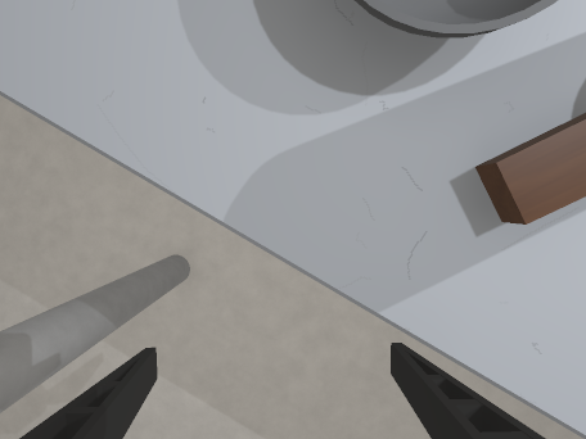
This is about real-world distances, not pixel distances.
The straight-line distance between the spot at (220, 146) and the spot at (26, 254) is 1269 millimeters.
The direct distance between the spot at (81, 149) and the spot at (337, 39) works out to 1165 millimeters.
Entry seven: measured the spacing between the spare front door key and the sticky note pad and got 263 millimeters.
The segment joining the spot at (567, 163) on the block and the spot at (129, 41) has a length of 183 millimeters.
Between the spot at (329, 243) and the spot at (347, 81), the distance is 69 millimeters.
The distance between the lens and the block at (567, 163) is 139 millimeters.
